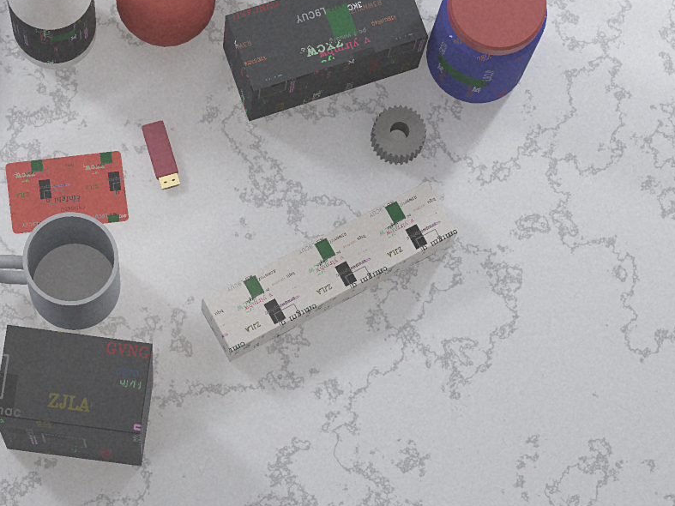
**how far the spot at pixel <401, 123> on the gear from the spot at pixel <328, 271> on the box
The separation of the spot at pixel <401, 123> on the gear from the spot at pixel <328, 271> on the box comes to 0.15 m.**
0.15 m.

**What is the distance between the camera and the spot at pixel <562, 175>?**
2.11 m.

